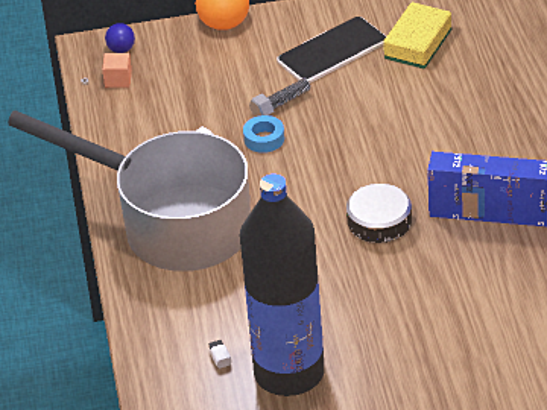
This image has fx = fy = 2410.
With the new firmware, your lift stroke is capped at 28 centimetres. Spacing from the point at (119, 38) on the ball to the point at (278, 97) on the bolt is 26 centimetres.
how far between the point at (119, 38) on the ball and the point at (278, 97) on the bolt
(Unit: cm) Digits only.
26
